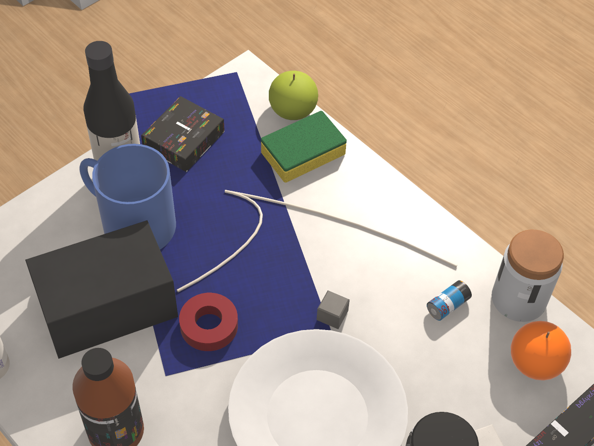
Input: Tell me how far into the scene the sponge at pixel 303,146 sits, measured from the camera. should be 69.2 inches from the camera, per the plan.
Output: approximately 53.4 inches
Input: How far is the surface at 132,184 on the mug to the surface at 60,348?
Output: approximately 9.4 inches
